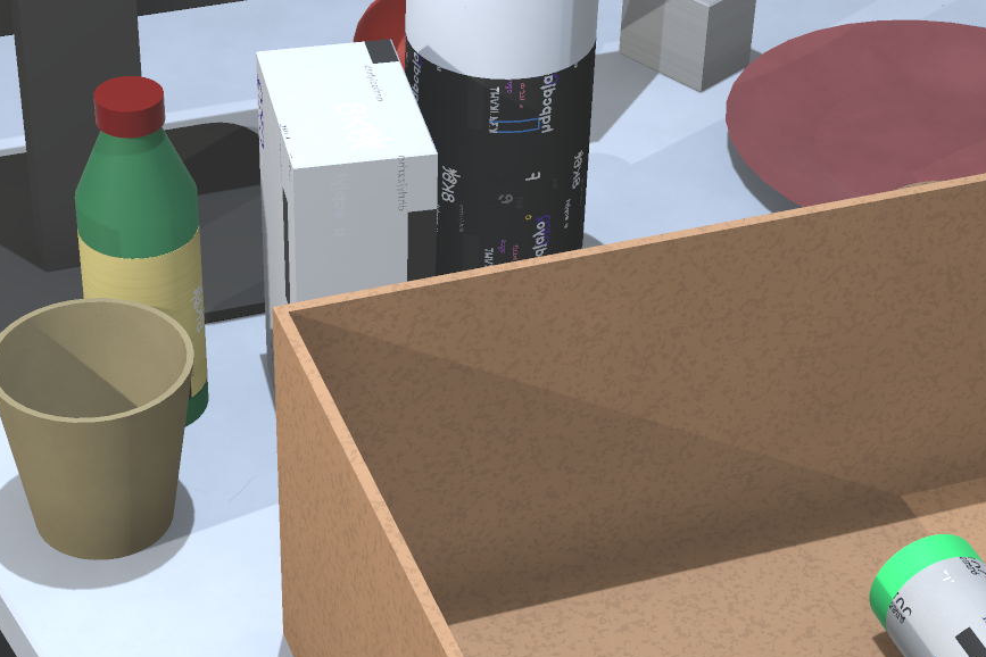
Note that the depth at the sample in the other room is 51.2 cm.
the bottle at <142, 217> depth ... 104 cm
